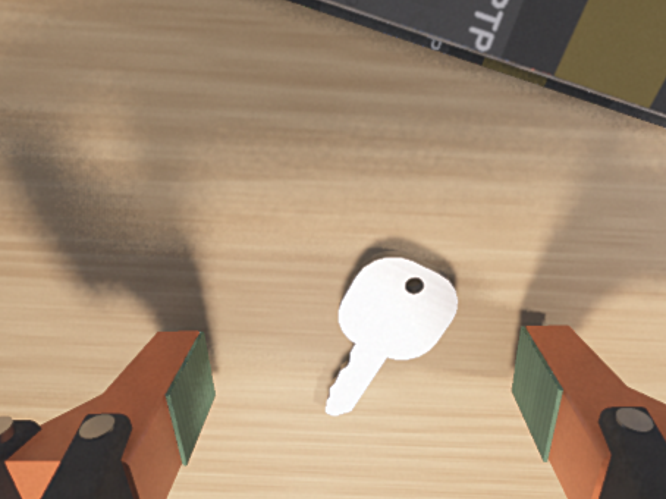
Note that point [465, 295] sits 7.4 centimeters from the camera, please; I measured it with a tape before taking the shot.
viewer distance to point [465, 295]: 7.4 centimeters
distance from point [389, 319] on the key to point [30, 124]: 6 centimeters
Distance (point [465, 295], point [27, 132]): 7 centimeters
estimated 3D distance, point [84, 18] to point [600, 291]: 8.5 centimeters
